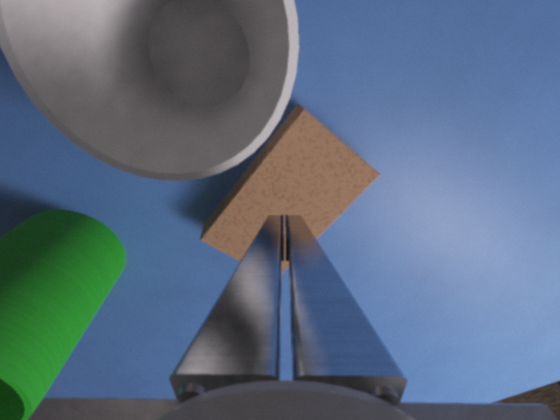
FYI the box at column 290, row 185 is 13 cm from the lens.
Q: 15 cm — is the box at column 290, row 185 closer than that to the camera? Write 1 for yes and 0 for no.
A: 1
